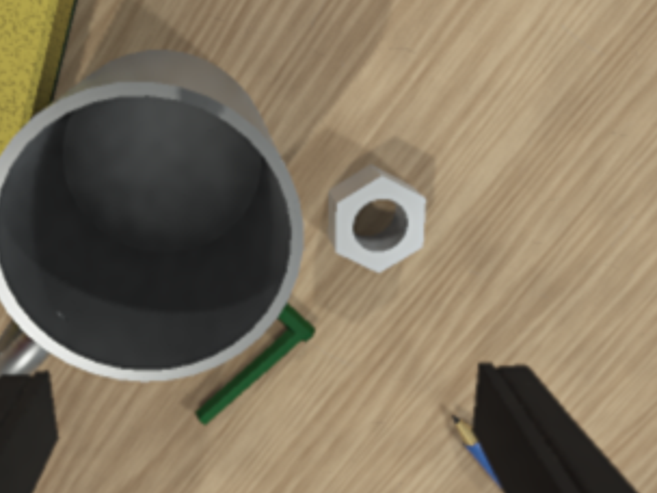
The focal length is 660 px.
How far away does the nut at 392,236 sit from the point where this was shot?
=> The depth of the nut at 392,236 is 25.1 cm.
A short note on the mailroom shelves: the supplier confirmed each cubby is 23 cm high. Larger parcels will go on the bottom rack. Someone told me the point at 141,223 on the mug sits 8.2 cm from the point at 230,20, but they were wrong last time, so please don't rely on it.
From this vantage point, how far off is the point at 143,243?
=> The point at 143,243 sits 23.9 cm from the camera.
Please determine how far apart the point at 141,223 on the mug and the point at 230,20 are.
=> Going straight from the point at 141,223 on the mug to the point at 230,20 covers 7.9 cm.
